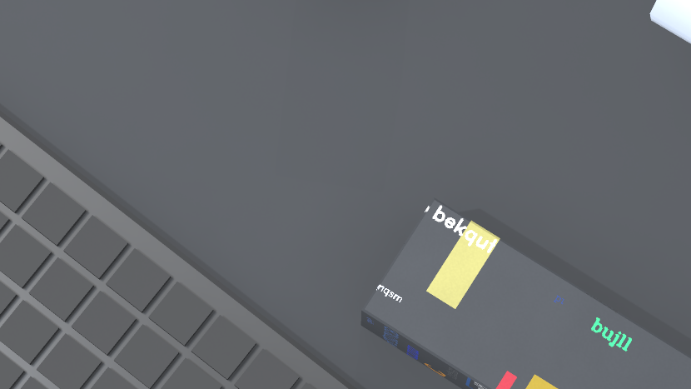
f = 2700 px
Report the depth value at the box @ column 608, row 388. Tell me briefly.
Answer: Approximately 91 cm.
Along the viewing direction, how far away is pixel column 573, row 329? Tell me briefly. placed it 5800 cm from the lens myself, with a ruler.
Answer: About 91.4 cm, going by the photo. Is 5800 cm a typo?
